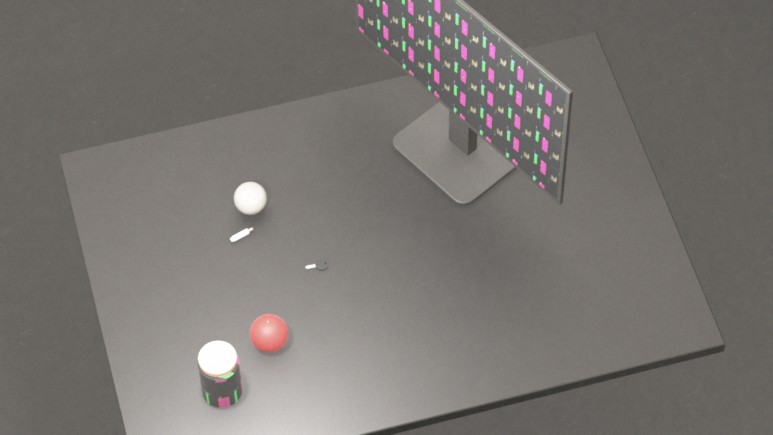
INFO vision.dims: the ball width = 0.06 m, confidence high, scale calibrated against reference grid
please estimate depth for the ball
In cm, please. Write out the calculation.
Real size ≈ 6.0 cm (given)
Endpoints: (238, 186), (261, 210)
Size in the image = √((261 − 238)² + (210 − 186)²) = 33 px
Focal length ≈ 2300 px
Distance = focal length × real size / size in the image = 2300 × 6.0 / 33 = 418.2 cm
